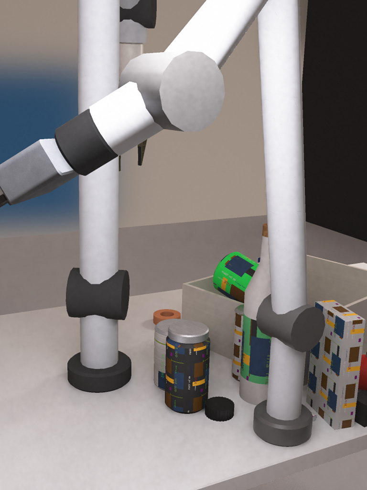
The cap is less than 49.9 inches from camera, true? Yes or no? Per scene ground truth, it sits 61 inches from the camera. no
